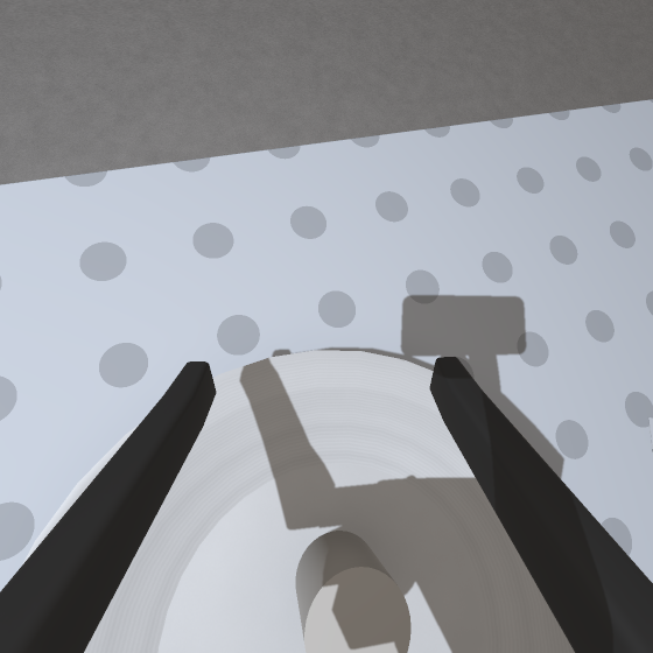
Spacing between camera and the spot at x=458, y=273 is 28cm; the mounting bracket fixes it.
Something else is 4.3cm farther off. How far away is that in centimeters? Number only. 32.3
